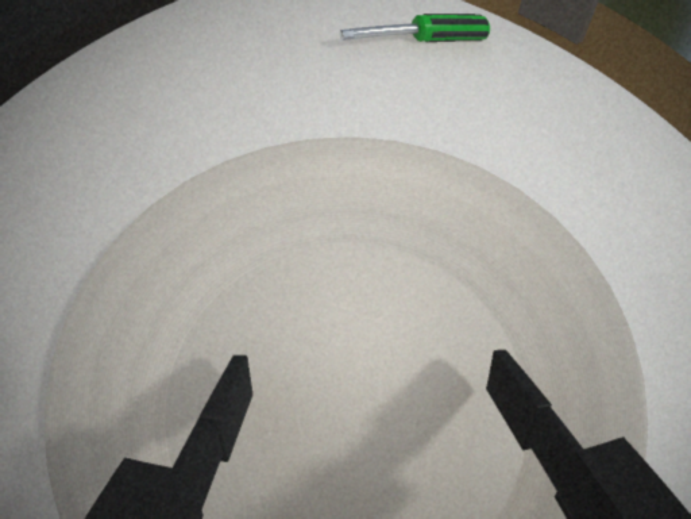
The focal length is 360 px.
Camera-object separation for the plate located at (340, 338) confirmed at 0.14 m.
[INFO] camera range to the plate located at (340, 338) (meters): 0.14
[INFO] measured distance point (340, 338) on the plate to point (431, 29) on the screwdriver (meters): 0.27
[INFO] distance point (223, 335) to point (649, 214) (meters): 0.27
